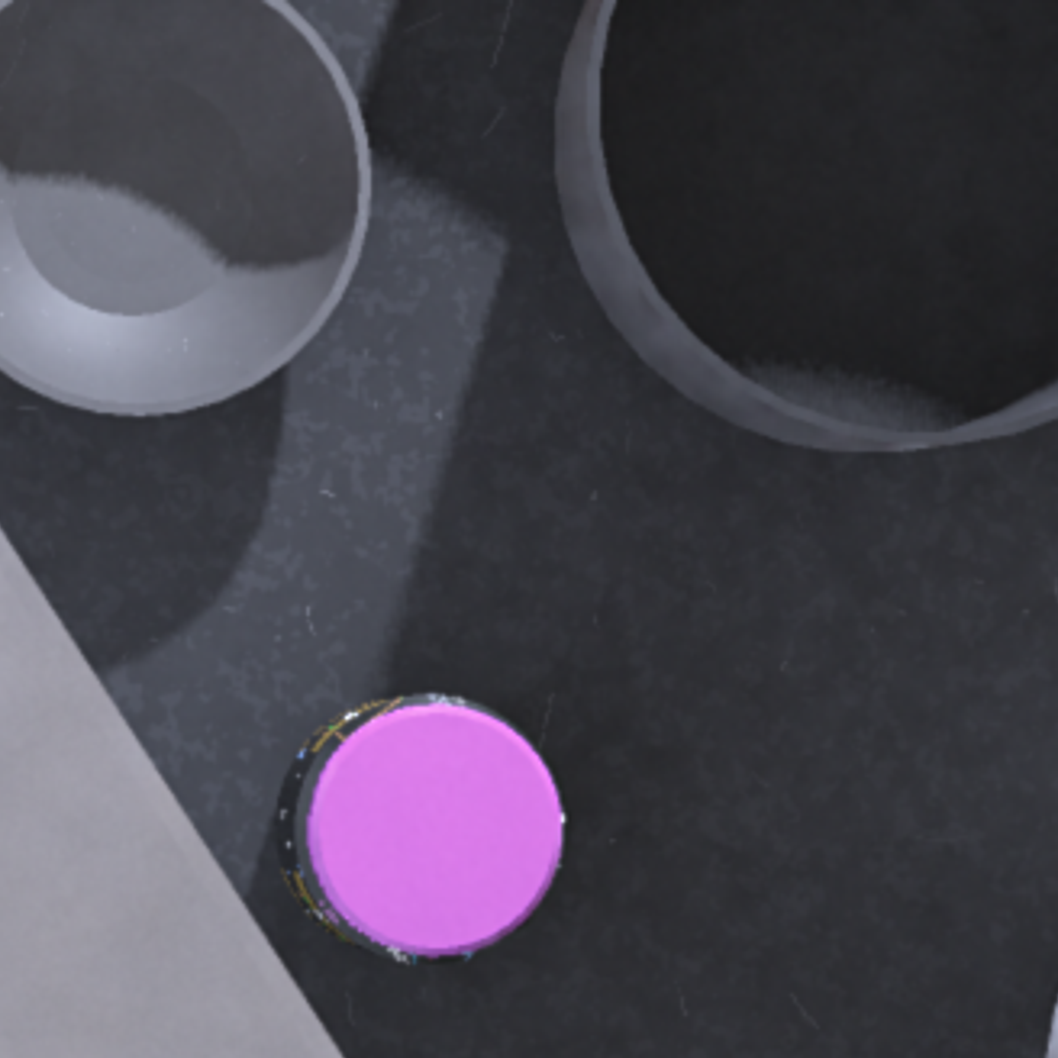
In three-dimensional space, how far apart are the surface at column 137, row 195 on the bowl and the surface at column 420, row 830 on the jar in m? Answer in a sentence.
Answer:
The surface at column 137, row 195 on the bowl and the surface at column 420, row 830 on the jar are 0.2 m apart.
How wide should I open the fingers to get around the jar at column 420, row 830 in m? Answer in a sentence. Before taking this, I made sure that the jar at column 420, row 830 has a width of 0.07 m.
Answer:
For the jar at column 420, row 830, the width is 0.07 m.
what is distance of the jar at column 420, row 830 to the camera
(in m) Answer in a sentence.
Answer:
The camera depth at the jar at column 420, row 830 is 1.48 m.
